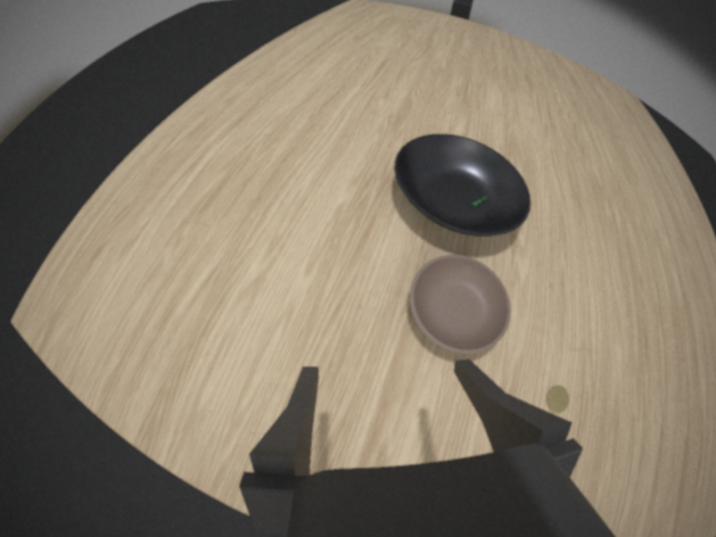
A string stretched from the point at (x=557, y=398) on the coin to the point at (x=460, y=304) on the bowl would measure 0.121m.
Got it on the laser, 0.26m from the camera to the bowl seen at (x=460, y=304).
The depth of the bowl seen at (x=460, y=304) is 0.26m.
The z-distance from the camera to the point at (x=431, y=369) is 0.235m.
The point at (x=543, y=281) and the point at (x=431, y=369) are 0.151m apart.
